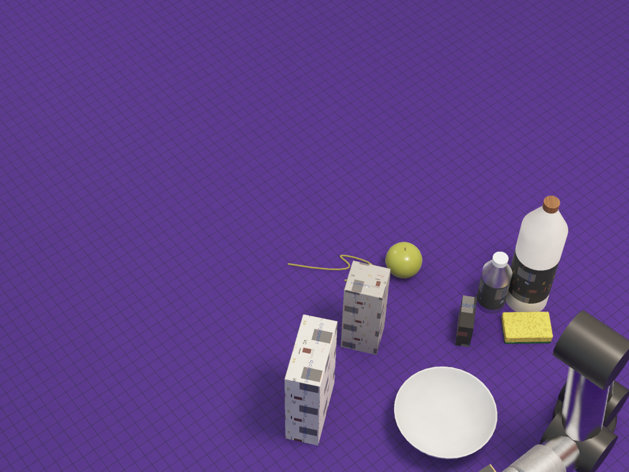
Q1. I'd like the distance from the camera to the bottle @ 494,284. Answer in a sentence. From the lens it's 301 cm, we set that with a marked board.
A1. It's 301 cm away.

